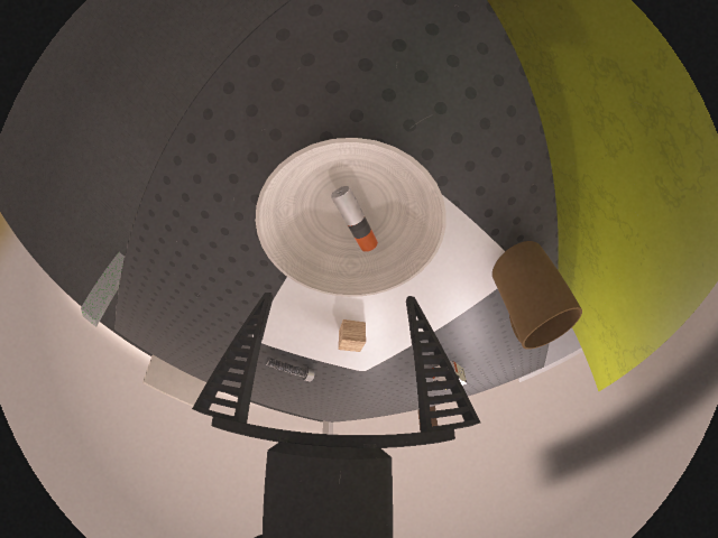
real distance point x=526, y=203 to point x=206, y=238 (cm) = 36.6
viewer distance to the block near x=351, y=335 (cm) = 33.6
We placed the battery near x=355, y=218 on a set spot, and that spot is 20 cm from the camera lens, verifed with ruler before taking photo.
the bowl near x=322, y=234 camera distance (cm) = 23.4
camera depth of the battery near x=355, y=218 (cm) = 20
